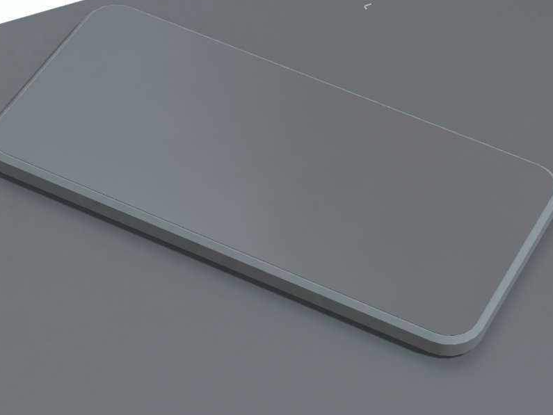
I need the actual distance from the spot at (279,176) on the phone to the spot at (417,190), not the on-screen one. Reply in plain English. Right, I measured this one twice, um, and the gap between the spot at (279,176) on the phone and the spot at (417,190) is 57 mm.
No need to estimate: it's 57 mm.
